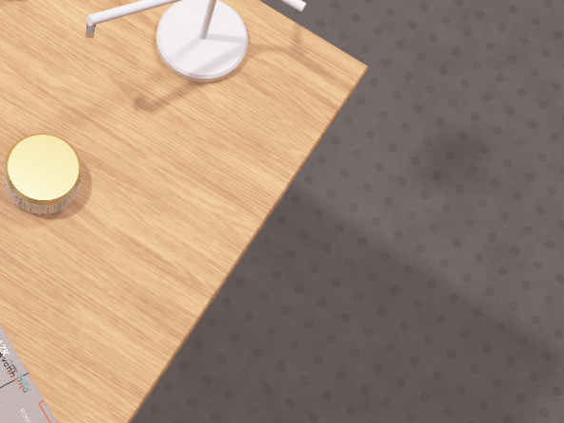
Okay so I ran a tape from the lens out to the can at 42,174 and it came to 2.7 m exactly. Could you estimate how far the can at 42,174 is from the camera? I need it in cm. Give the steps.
Depth = 270.0 cm (as stated)
So the depth is 270.0 cm.
